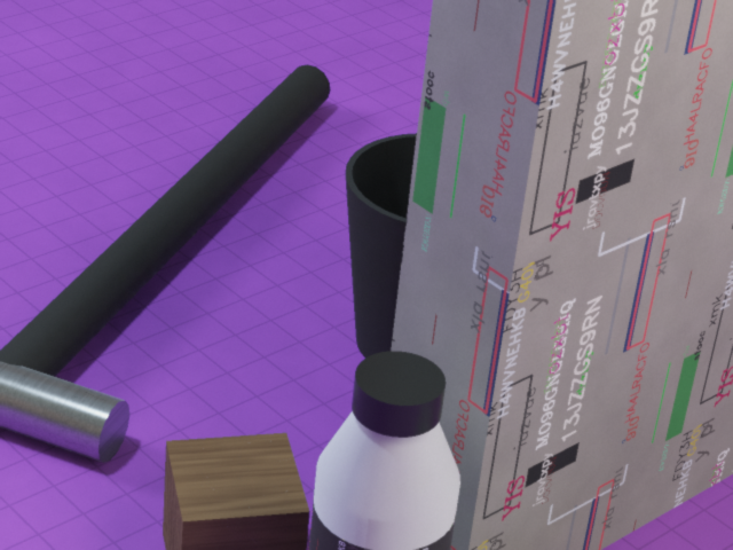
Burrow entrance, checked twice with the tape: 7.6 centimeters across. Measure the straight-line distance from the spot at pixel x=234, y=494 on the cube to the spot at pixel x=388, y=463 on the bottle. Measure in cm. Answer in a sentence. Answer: Taking depth into account, the spot at pixel x=234, y=494 on the cube and the spot at pixel x=388, y=463 on the bottle are 9.7 cm apart.
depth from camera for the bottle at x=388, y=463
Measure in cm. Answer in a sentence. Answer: Along the camera's viewing axis, the bottle at x=388, y=463 is 59.5 cm out.
